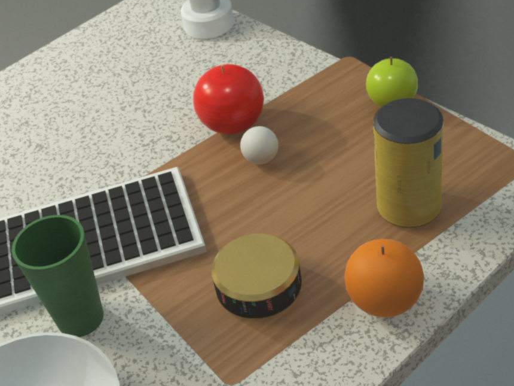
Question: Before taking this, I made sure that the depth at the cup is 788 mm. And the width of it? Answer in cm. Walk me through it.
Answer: Depth ≈ 78.8 cm (from the question)
Edge pixels: (36, 293), (90, 259)
Apparent size = √((90 - 36)² + (293 - 259)²) = 64 px
Focal length ≈ 870 px
Actual size = depth × apparent size / focal length = 78.8 × 64 / 870 = 5.8 cm
